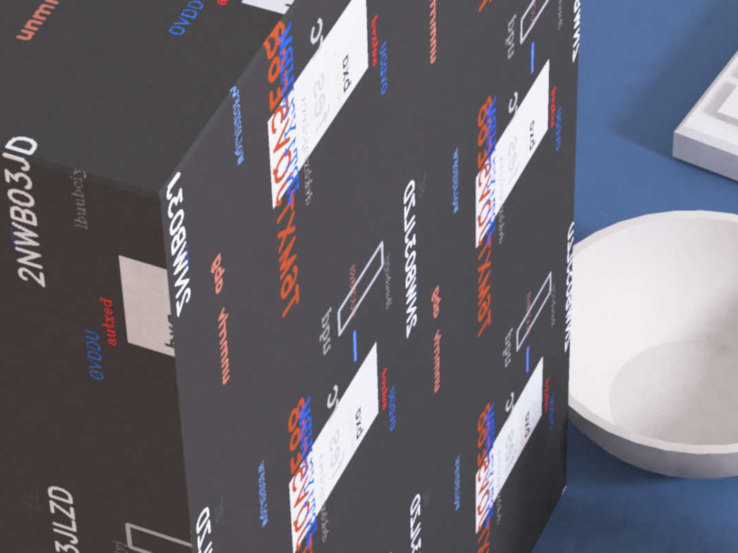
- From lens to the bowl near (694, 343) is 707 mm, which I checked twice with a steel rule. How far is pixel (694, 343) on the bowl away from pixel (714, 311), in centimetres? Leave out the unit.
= 0.8
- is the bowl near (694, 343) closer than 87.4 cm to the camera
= Yes
